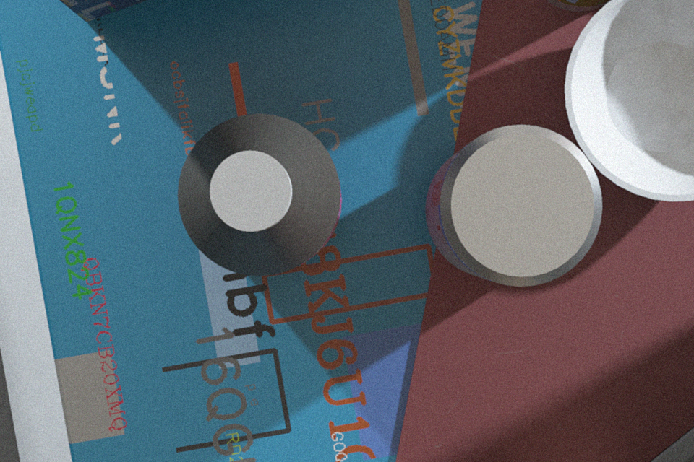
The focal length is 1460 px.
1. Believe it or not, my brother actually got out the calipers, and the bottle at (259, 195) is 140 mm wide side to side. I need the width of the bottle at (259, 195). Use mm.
140 mm.
